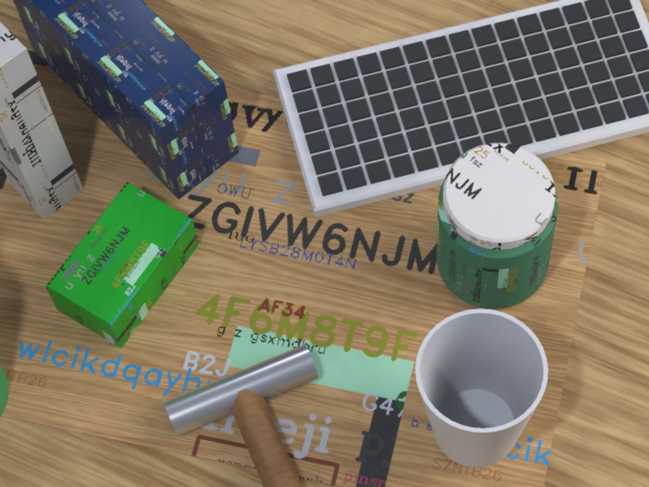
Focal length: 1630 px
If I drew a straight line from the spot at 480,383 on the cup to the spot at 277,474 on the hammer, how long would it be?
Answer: About 16.2cm apart.
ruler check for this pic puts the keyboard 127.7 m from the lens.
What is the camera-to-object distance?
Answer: That 127.7 m doesn't fit this picture. I'd estimate 127.7cm.
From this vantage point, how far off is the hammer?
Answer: Somewhere near 114.7cm.
